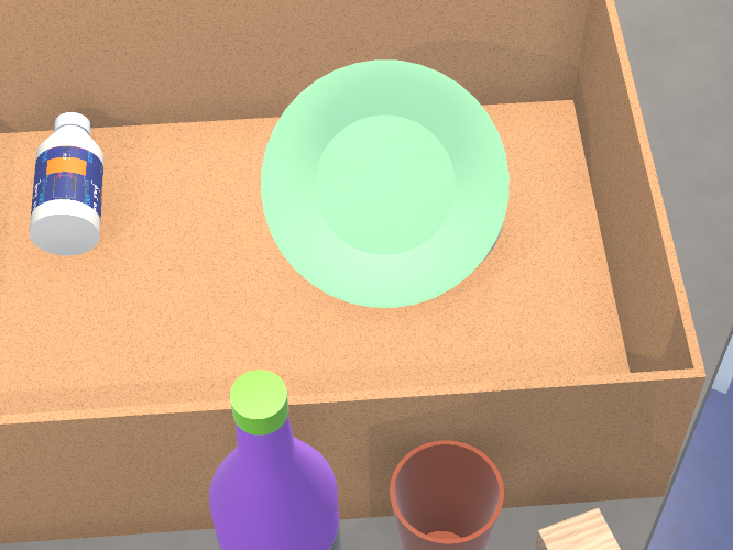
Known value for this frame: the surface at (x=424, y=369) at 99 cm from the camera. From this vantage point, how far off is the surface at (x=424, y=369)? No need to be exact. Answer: 99 cm
